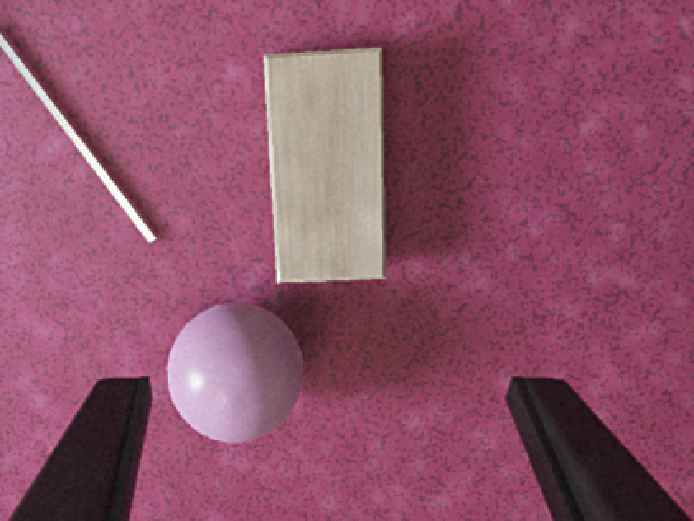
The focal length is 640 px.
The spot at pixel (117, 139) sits 183 millimeters from the camera.
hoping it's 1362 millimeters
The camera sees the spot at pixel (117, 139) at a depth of 183 millimeters.
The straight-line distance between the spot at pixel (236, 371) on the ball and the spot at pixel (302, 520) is 87 millimeters.
